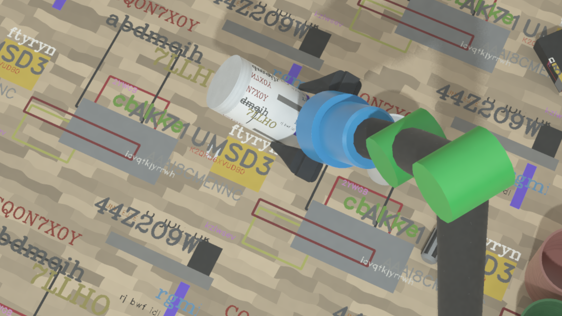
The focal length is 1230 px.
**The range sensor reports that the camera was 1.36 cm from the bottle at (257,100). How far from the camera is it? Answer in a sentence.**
I think there's been a mix-up: it looks like 1.36 meters, not 1.36 cm.

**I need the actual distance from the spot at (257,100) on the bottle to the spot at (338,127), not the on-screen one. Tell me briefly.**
Close to 0.16 meters.

